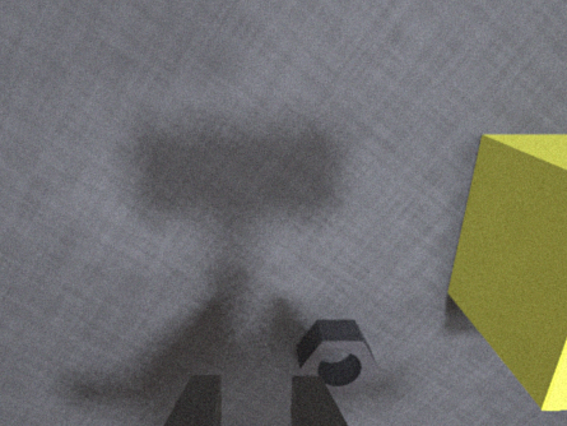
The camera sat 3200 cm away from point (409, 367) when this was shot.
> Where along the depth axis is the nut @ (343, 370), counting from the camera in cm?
Roughly 17.7 cm.
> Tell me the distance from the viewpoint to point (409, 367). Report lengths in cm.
About 18.7 cm, going by the photo. Is 3200 cm a typo?
